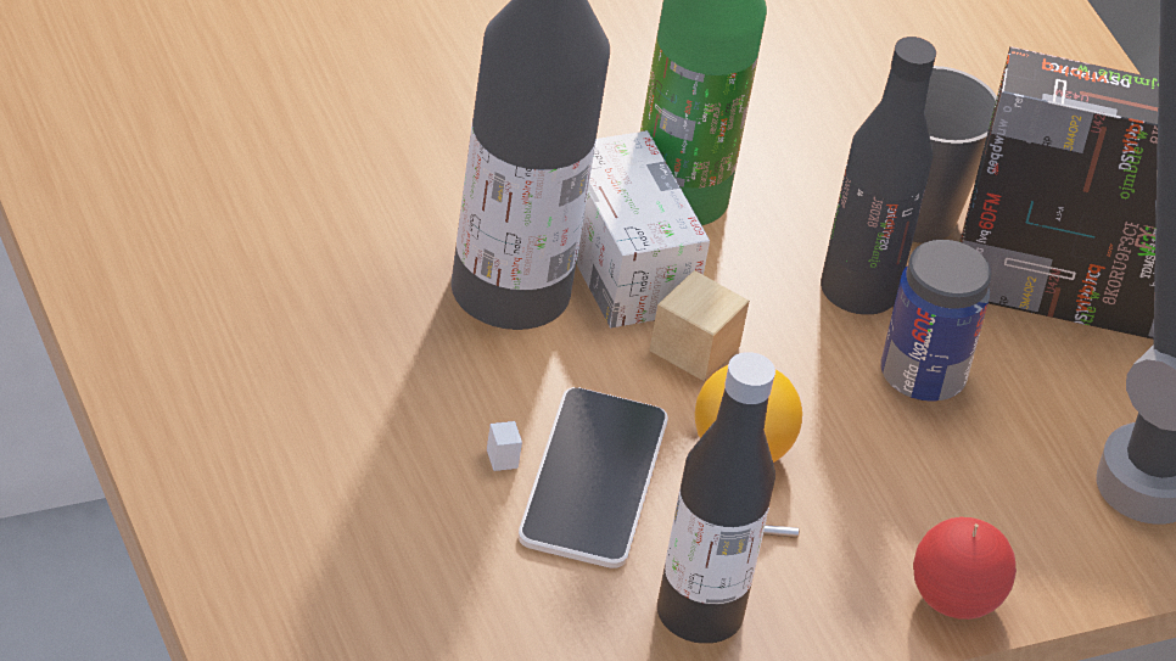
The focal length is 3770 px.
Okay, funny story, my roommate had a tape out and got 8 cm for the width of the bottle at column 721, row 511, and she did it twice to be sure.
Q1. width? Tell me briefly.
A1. That's given as 8 cm.

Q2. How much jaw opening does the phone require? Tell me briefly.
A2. 10 cm

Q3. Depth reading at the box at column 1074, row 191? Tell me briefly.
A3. 368 cm from the camera.

